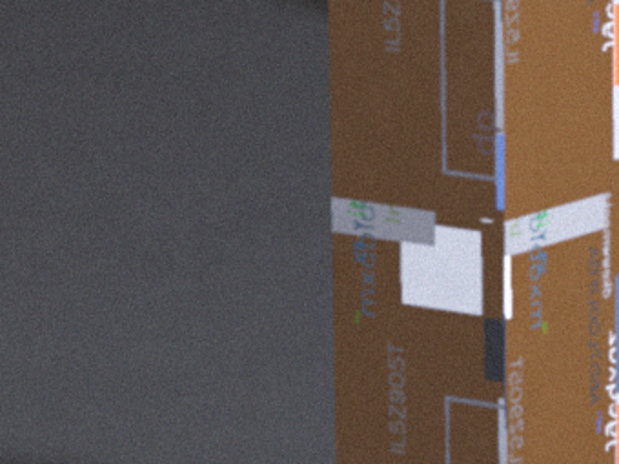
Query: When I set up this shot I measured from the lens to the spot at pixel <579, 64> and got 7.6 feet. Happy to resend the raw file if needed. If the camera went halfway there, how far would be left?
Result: Going by the figure you gave, it's 3.8 feet.
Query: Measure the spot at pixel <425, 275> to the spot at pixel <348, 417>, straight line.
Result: 0.2 feet
